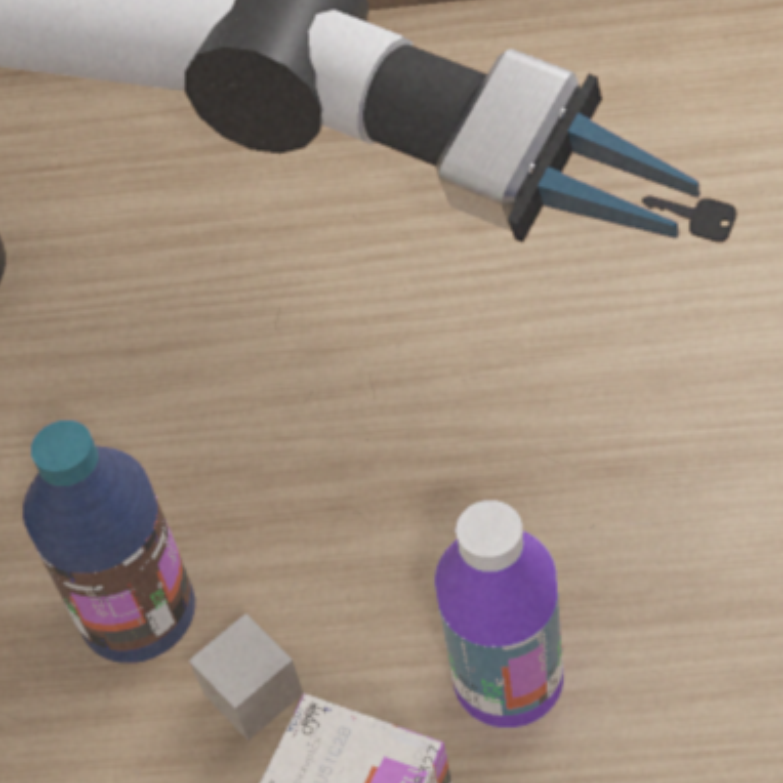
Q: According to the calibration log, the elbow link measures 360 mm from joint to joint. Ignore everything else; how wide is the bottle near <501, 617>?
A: For the bottle near <501, 617>, the width is 56 mm.
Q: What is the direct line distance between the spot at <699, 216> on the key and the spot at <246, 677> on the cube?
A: The straight-line distance between the spot at <699, 216> on the key and the spot at <246, 677> on the cube is 327 mm.
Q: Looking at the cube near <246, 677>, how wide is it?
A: The cube near <246, 677> has a width of 43 mm.
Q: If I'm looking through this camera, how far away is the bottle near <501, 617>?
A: Measured from the camera, the bottle near <501, 617> is 814 mm away.
